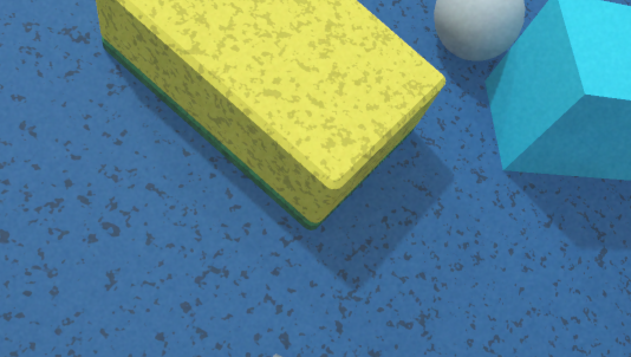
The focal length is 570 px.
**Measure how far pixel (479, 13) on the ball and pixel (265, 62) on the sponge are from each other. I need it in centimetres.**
~9.8 centimeters.

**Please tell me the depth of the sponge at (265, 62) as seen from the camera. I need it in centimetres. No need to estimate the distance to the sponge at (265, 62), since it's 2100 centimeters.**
Roughly 19.2 centimeters. The 2100 centimeters figure must have the wrong number or unit.

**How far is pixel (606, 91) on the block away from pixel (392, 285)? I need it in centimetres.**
~10.3 centimeters.

